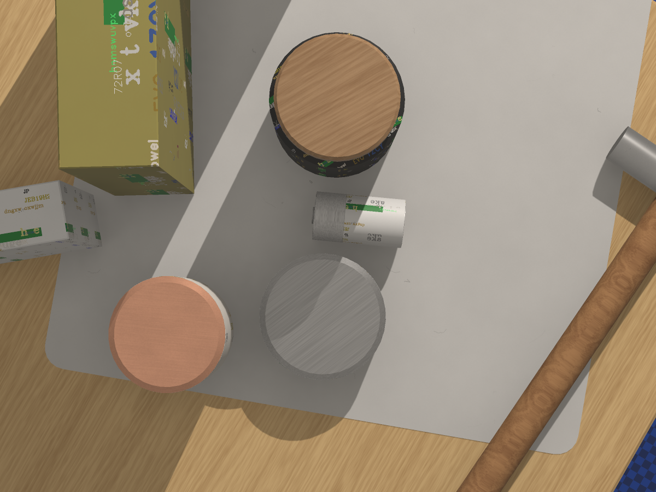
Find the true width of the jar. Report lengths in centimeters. 8.6cm
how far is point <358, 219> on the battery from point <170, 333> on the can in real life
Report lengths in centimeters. 16.1cm
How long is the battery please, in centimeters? 6.2cm
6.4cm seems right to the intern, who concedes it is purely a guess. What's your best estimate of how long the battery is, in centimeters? 6.2cm
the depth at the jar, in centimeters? 118.2cm
